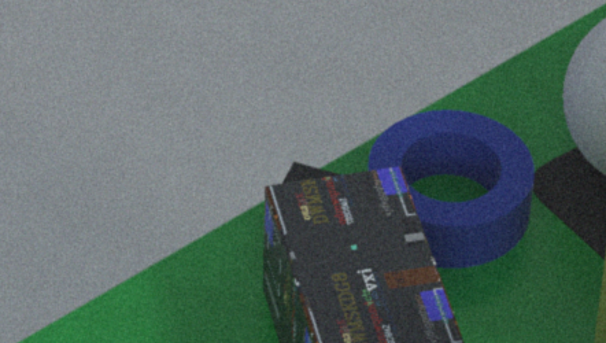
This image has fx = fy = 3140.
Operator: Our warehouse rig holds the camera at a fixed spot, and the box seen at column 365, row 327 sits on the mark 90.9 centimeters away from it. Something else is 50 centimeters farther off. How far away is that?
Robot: It works out to 140.9 centimeters.
